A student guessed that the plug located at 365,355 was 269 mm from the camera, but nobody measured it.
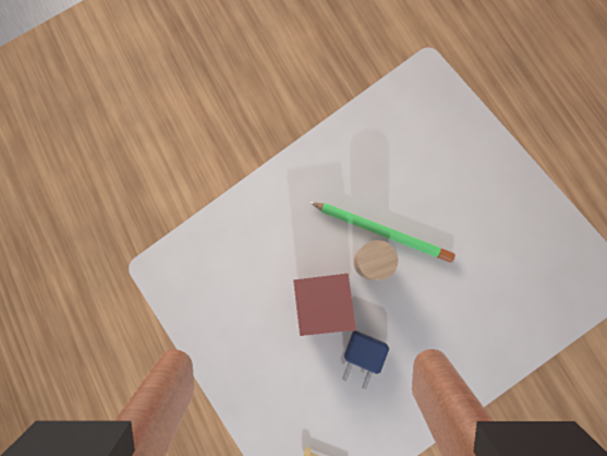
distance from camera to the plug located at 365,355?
308 mm.
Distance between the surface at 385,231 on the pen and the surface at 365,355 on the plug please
114 mm.
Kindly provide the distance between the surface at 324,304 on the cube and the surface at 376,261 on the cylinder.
57 mm.
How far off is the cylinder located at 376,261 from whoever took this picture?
290 mm.
